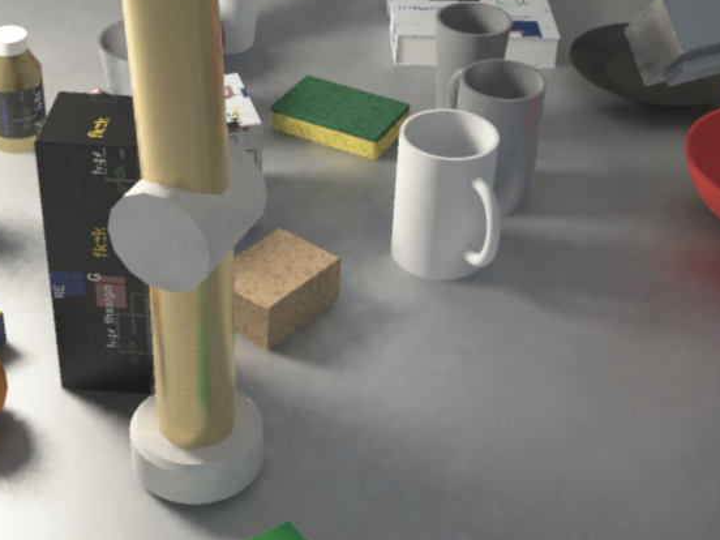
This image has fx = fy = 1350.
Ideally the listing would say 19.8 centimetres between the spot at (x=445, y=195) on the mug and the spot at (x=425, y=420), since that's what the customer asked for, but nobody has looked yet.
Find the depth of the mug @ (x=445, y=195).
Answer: Looks like 101.5 centimetres.
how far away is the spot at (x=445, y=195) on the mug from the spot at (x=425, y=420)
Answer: 18.1 centimetres
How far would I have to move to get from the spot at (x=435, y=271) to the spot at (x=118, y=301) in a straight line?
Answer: Close to 27.6 centimetres.
